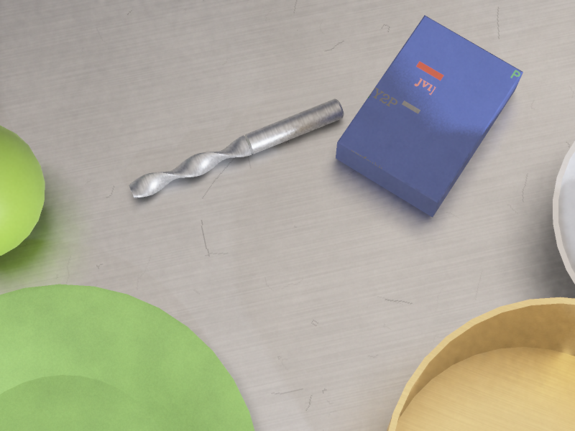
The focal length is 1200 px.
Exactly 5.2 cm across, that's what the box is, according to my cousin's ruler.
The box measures 5.2 cm across.
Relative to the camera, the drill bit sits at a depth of 53.4 cm.
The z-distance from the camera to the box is 52.3 cm.
